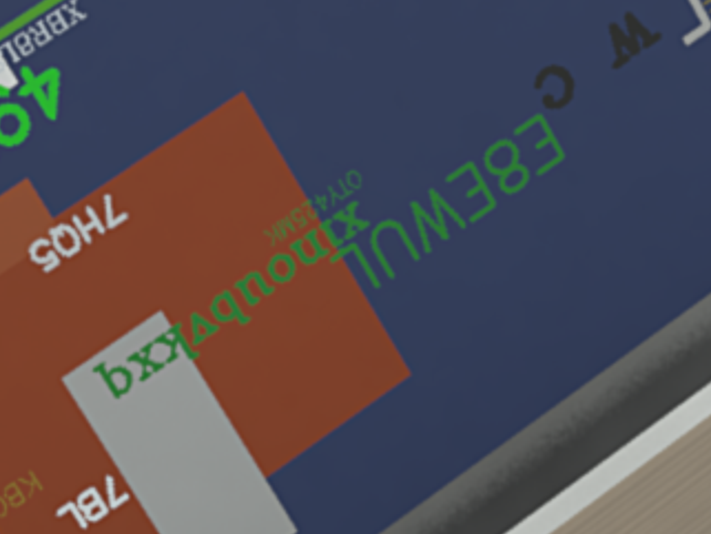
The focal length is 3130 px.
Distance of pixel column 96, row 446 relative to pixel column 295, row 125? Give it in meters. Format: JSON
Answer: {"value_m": 0.063}
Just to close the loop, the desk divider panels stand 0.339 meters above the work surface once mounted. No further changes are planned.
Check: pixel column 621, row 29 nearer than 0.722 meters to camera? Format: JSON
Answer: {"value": true}
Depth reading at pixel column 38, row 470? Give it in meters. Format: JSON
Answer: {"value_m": 0.508}
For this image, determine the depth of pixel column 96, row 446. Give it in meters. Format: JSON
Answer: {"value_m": 0.511}
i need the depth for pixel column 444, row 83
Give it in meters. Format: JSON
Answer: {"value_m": 0.529}
